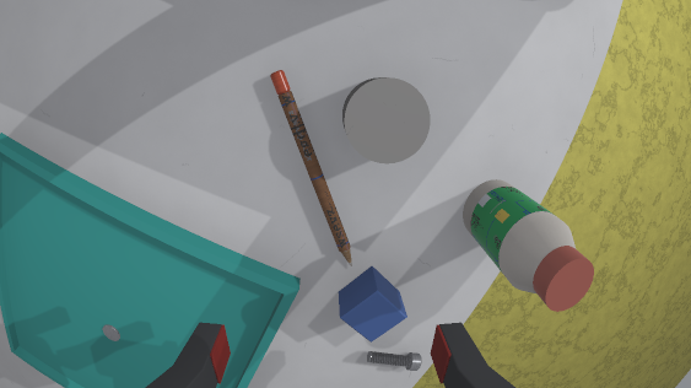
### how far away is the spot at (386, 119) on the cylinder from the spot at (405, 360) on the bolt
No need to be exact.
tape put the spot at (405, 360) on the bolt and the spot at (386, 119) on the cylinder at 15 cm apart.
15 cm

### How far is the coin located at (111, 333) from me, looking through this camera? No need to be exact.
about 19 cm

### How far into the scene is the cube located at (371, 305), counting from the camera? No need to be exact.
about 16 cm

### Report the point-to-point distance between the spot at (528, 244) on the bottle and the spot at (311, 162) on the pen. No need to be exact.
about 10 cm

